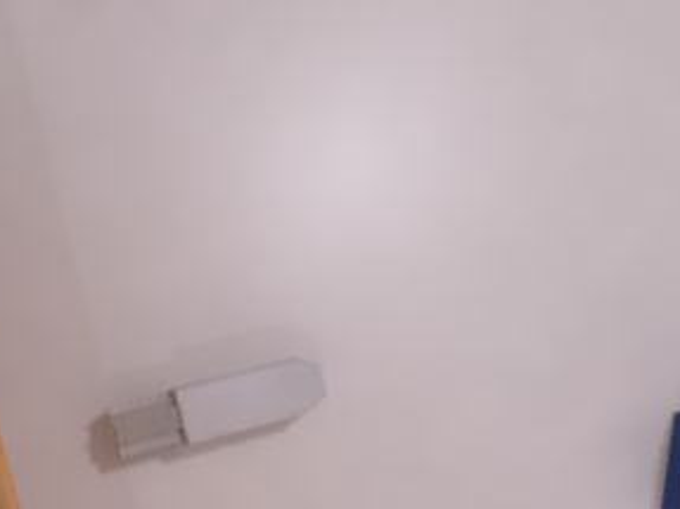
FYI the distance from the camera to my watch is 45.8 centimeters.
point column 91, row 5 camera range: 30.3 centimeters
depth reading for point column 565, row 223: 33 centimeters
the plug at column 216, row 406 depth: 28.2 centimeters
